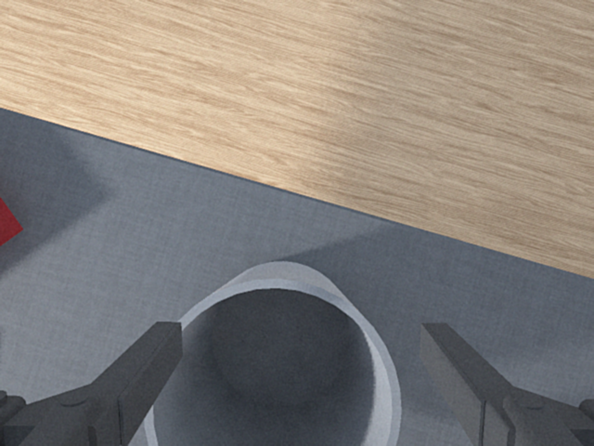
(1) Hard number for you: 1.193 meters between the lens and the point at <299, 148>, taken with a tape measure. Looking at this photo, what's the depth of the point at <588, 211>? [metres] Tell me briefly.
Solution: Depth: 1.197 meters.
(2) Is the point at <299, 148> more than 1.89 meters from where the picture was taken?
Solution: No
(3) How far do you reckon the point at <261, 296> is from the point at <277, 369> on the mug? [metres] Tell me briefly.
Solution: I get 0.055 meters.
